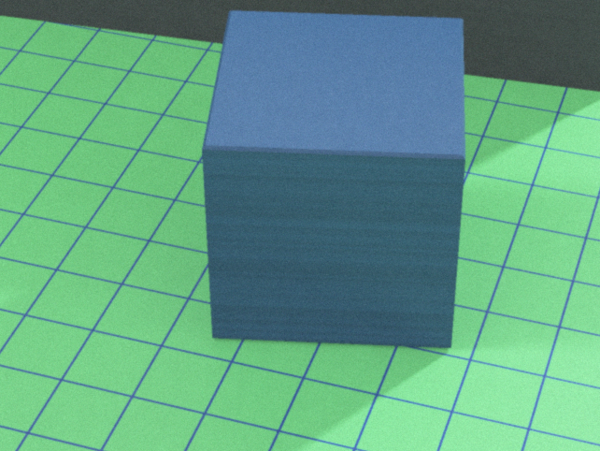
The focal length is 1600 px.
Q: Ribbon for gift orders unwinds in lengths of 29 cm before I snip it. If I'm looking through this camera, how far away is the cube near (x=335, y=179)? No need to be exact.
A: 39 cm
